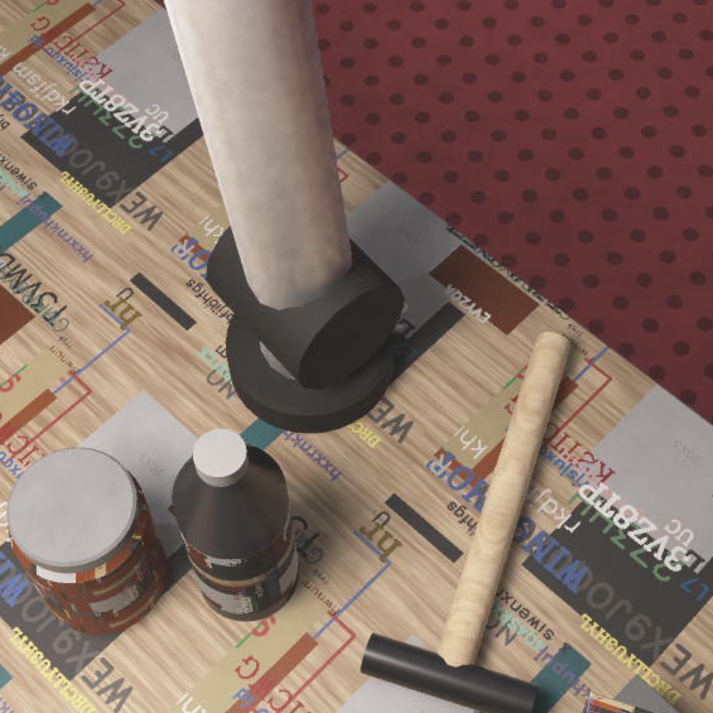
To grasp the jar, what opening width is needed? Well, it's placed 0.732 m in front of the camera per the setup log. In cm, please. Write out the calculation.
Depth = 73.2 cm (as stated)
Opposite edges: (27, 571), (150, 510)
Apparent size = √((150 − 27)² + (571 − 510)²) = 137 px
Focal length ≈ 1420 px
Actual size = depth × apparent size ÷ focal length = 73.2 × 137 ÷ 1420 = 7.1 cm
